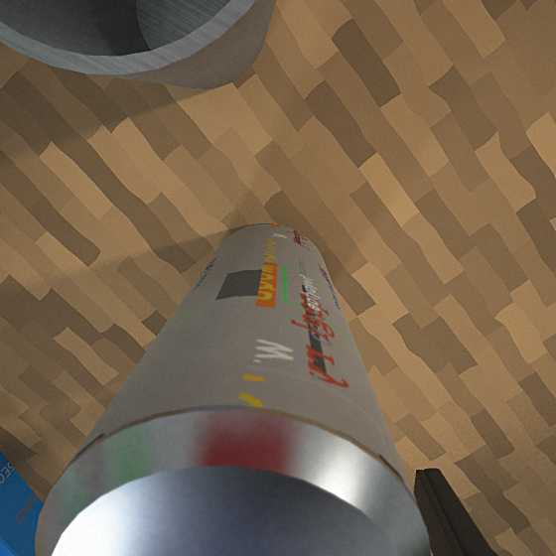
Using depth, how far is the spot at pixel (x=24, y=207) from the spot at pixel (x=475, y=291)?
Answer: ~204 millimetres
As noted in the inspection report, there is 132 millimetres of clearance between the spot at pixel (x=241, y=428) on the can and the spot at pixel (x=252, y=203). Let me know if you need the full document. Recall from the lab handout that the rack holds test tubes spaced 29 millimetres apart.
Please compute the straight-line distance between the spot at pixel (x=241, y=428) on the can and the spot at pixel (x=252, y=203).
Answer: 132 millimetres
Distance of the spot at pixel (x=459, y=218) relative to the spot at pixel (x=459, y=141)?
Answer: ~32 millimetres
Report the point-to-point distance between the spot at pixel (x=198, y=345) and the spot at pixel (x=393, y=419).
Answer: ~167 millimetres
